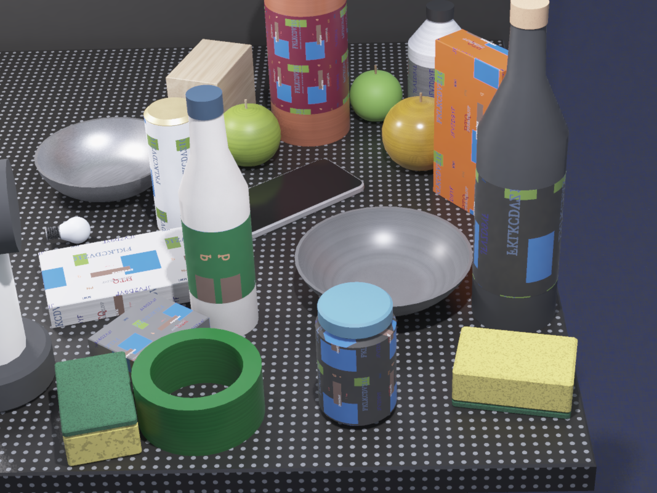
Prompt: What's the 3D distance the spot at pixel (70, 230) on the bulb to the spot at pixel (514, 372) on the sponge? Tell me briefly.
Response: That's roughly 48.1 centimeters.

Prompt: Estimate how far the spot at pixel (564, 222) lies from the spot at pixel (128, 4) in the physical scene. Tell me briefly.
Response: 115.7 centimeters or so.

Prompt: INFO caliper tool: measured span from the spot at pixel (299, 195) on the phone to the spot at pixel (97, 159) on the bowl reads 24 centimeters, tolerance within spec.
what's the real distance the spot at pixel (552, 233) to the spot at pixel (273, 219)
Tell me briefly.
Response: 32.2 centimeters

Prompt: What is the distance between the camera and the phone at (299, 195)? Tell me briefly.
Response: 138.7 centimeters from the camera.

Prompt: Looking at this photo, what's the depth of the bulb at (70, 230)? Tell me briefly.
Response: It's 132.4 centimeters away.

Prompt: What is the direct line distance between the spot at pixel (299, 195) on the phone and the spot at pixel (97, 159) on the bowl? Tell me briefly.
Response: From what you told me, 24 centimeters.

